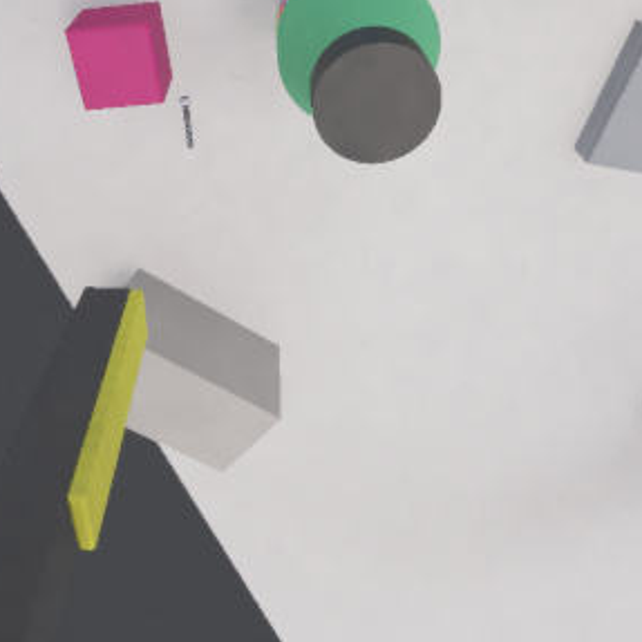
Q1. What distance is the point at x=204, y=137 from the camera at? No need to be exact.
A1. 29 cm

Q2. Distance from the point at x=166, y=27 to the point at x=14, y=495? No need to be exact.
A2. 23 cm

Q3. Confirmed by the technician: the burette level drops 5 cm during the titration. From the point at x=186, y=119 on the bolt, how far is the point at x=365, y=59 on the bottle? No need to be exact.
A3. 15 cm

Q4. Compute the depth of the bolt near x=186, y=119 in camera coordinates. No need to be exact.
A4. 28 cm

